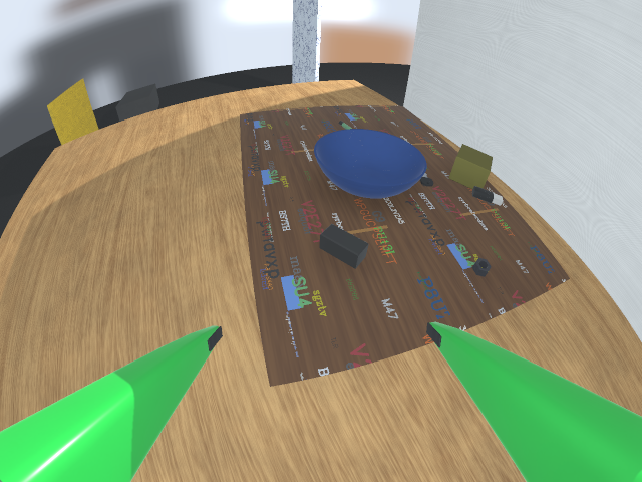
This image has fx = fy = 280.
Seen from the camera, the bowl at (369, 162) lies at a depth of 17 inches.
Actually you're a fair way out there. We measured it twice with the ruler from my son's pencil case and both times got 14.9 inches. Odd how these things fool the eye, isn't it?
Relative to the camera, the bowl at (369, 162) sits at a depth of 14.9 inches.
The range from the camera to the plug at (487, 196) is 13.3 inches.
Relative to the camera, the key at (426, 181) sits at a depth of 14.2 inches.
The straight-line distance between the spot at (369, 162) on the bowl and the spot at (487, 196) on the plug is 6.8 inches.
